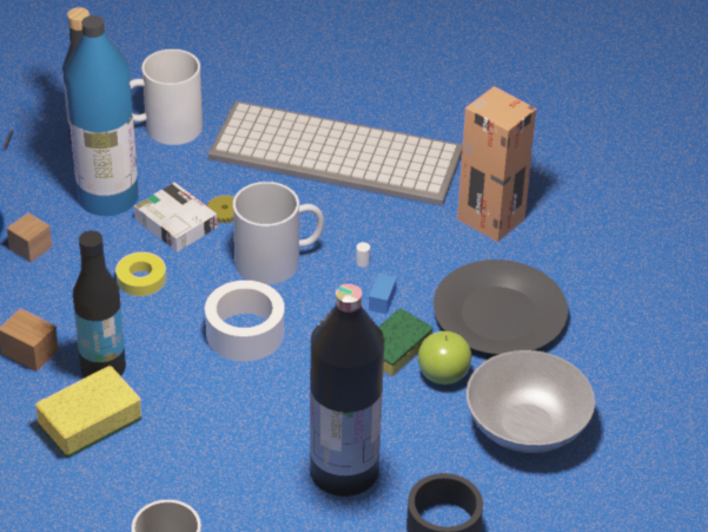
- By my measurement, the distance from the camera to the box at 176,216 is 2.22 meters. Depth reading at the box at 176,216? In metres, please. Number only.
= 2.22
